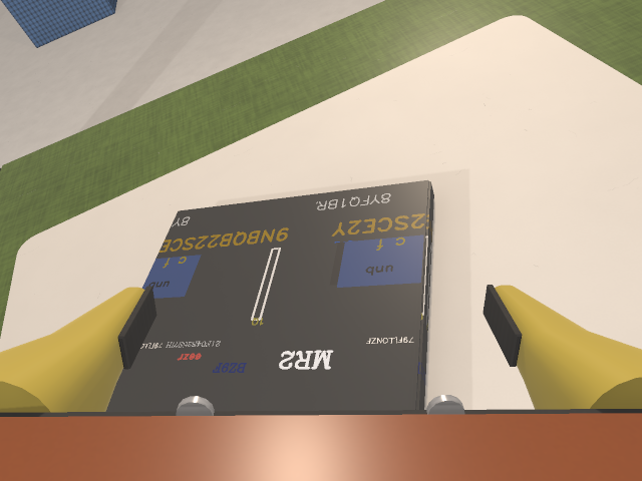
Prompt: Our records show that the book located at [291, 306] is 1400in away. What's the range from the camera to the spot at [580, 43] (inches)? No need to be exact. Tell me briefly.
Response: 12in or so.

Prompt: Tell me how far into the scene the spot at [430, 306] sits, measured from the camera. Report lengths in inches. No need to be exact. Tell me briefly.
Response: 9in from the camera.

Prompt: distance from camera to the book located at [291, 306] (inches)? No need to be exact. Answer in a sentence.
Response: I think there's been a mix-up: it looks like 9in, not 1400in.

